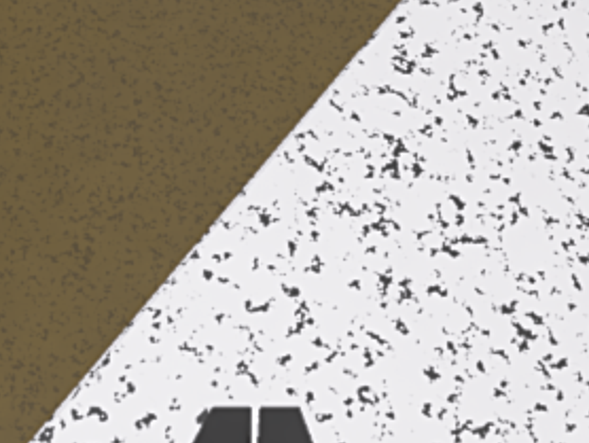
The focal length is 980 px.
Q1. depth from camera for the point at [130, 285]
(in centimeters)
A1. 129.9

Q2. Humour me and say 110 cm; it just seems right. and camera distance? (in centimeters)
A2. 129.9

